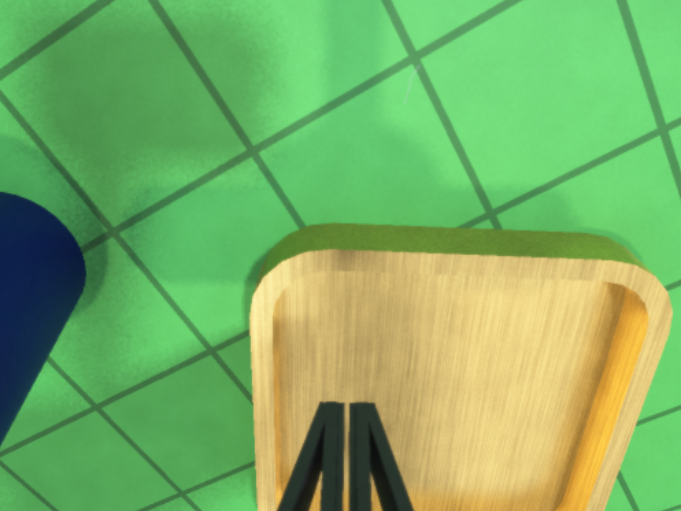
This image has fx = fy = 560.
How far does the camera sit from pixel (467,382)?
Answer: About 7.4 inches
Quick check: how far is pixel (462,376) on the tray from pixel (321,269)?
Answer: About 2.7 inches
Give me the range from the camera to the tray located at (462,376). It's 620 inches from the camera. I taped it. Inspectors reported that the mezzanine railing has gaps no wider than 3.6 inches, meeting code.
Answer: I think there's been a mix-up: it looks like 7.3 inches, not 620 inches.
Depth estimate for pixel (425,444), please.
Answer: About 7.9 inches
